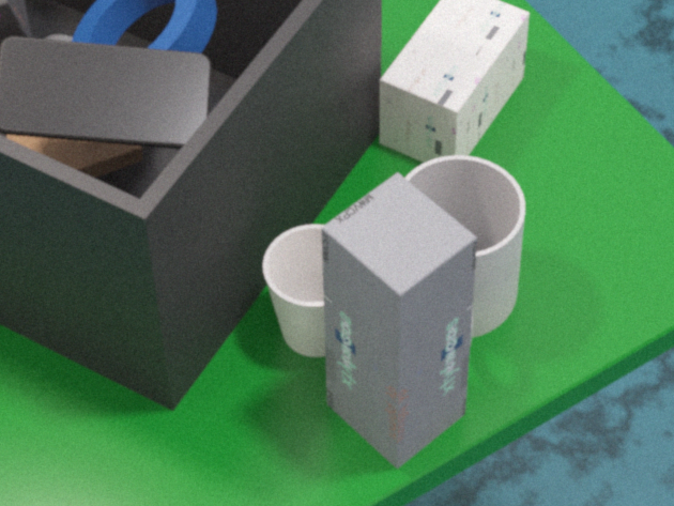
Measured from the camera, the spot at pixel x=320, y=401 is 1.4 metres away.
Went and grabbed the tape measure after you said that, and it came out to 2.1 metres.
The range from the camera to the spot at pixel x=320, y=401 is 2.1 metres.
